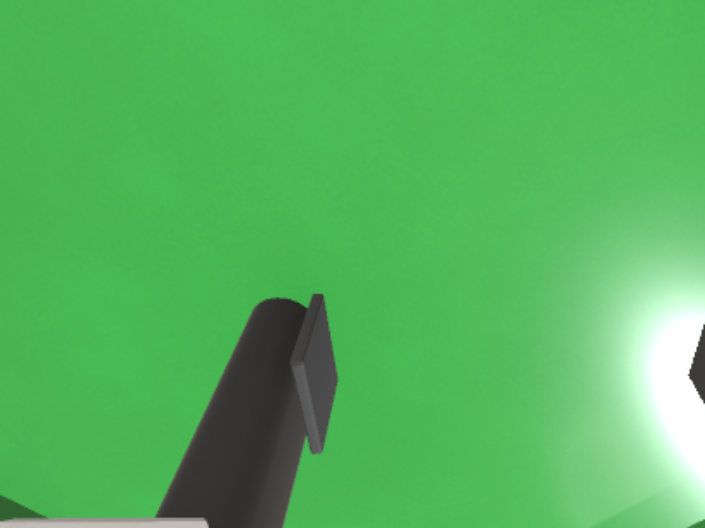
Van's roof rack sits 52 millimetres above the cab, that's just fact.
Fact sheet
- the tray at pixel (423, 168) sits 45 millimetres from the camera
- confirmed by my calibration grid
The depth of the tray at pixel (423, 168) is 45 millimetres.
